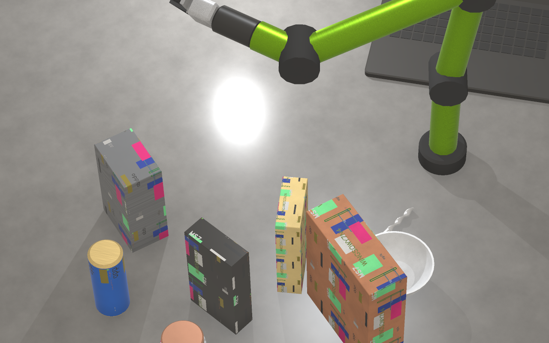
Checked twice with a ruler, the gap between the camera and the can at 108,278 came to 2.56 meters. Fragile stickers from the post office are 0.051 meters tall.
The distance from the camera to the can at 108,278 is 2.56 meters.
